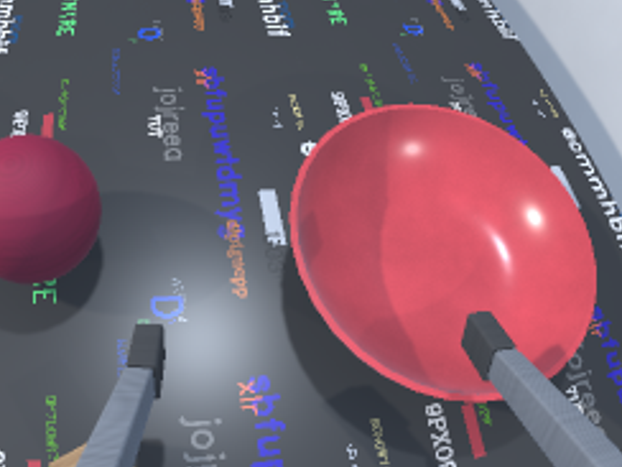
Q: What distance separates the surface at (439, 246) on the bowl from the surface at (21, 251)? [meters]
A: 0.202
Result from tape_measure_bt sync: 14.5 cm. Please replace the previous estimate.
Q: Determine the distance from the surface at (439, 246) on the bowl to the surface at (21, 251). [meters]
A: 0.145
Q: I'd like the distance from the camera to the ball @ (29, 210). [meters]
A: 0.136
